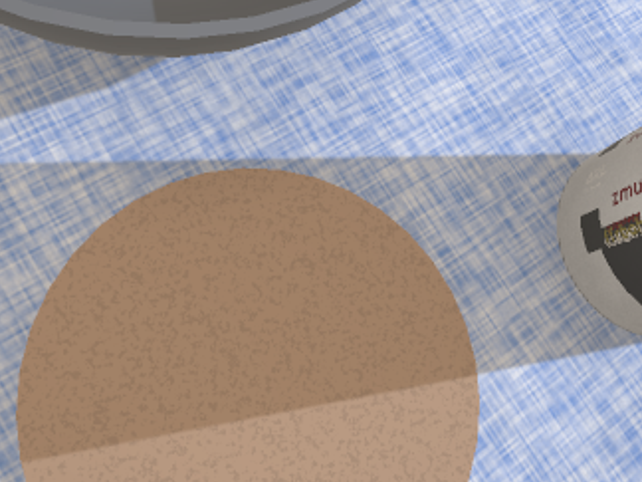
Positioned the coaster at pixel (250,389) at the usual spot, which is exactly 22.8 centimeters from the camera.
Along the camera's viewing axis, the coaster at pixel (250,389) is 22.8 centimeters out.
